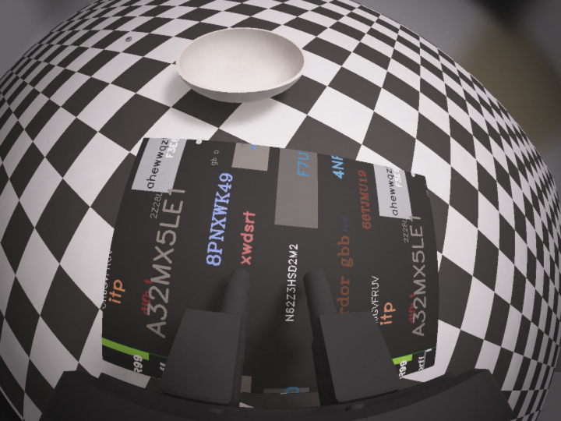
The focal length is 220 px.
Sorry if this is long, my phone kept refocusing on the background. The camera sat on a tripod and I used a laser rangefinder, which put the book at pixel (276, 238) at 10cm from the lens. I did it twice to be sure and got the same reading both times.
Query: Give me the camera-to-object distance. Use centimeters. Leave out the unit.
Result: 10
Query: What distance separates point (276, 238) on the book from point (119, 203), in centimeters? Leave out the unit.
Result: 8.9
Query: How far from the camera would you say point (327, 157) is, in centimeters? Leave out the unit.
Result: 11.9
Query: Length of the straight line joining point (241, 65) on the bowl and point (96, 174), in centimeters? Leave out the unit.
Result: 13
